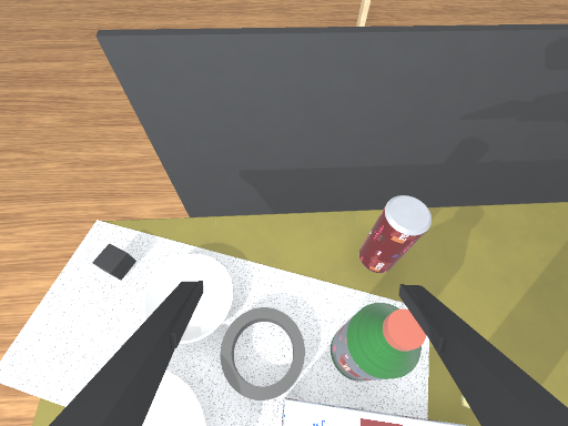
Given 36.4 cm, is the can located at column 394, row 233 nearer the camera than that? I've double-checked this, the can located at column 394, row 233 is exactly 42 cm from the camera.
no
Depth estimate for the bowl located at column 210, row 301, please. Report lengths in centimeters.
51.1 cm
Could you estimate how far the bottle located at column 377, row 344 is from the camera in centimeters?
31.4 cm
